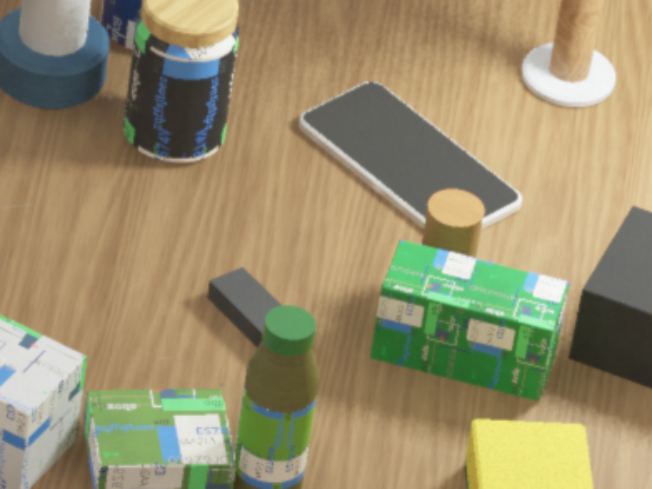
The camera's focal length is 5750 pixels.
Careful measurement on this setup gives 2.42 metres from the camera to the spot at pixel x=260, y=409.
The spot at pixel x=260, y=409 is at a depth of 2.42 metres.
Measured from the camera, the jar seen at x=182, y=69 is 2.58 metres away.
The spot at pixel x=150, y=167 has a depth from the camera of 2.61 metres.
